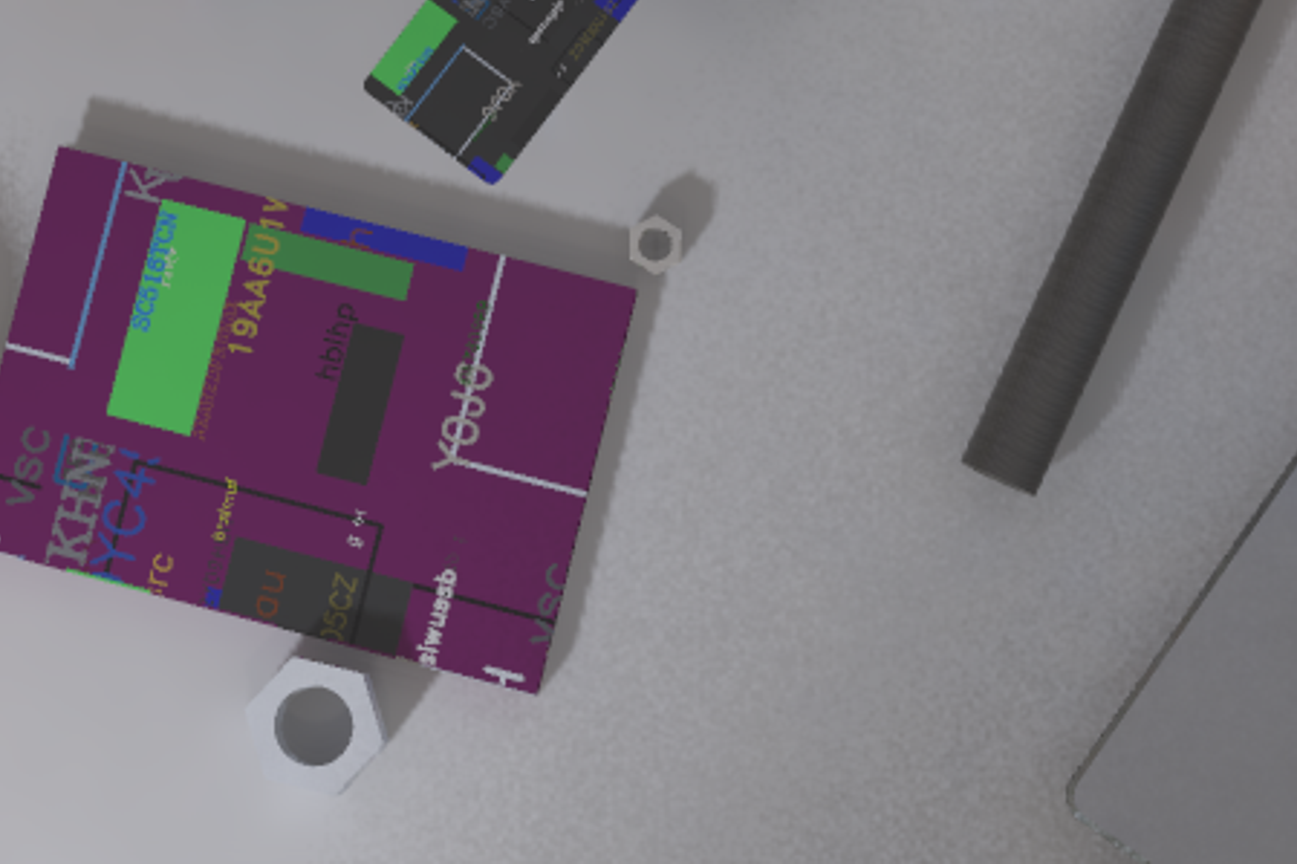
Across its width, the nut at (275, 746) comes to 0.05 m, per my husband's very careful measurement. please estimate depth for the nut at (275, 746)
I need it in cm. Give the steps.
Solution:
True size ≈ 5.0 cm, as given
Edge pixels: (246, 709), (386, 742)
Size in the image = sqrt((386 - 246)^2 + (742 - 709)^2) = 144 px
Focal length ≈ 4590 px
Distance = focal length * true size / size in the image = 4590 * 5.0 / 144 = 159.4 cm
